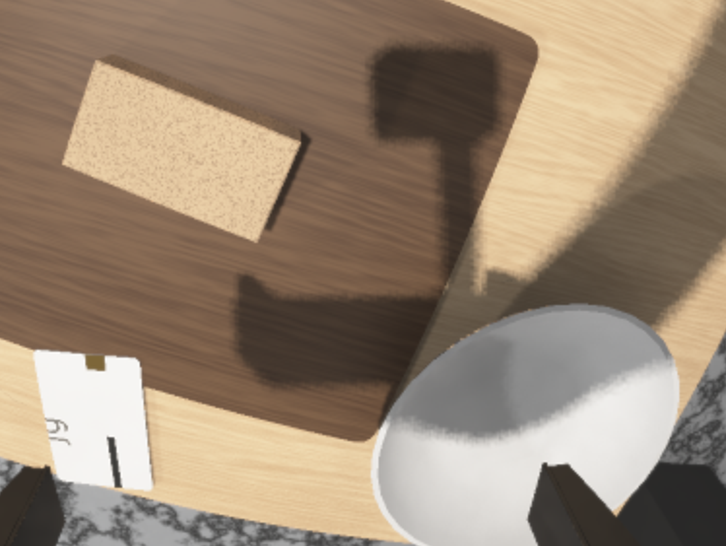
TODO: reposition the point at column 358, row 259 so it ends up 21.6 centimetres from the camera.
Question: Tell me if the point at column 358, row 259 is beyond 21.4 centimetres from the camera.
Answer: Yep

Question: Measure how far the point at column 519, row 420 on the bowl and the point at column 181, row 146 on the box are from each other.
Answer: 21.3 centimetres

